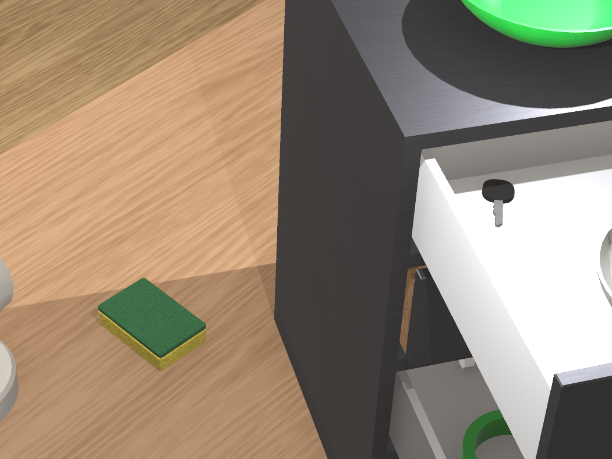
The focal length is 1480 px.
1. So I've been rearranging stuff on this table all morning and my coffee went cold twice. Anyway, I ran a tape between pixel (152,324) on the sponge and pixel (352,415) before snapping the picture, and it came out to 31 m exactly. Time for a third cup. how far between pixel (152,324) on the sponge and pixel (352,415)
About 31 cm, going by the photo. Is 31 m a typo?
